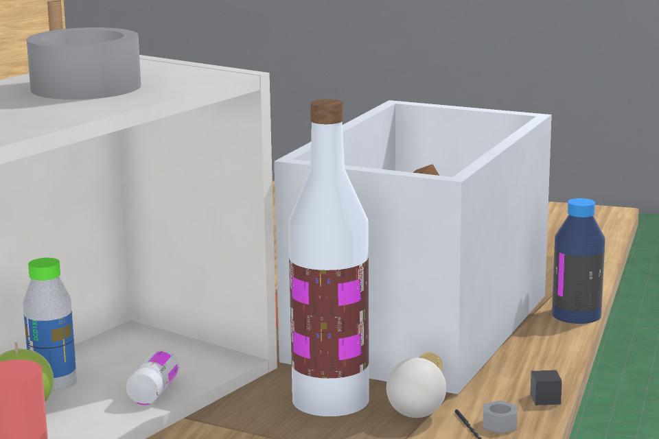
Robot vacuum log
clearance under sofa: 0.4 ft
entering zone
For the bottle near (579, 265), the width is 0.2 ft.
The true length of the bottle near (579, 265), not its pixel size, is 0.5 ft.
